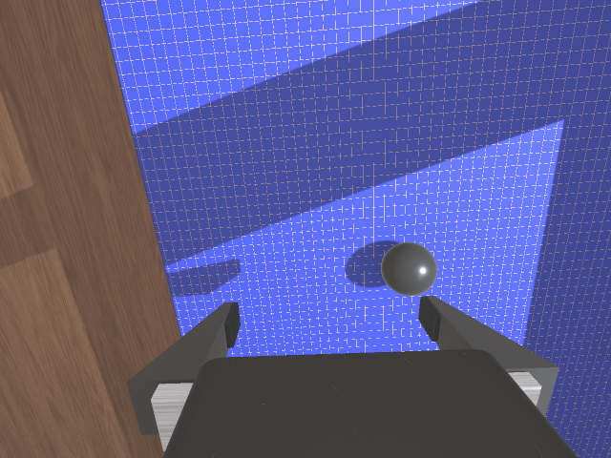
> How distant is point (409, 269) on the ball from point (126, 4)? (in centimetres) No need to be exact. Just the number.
25
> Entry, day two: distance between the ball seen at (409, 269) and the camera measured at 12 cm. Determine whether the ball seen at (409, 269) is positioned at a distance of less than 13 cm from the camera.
Yes.
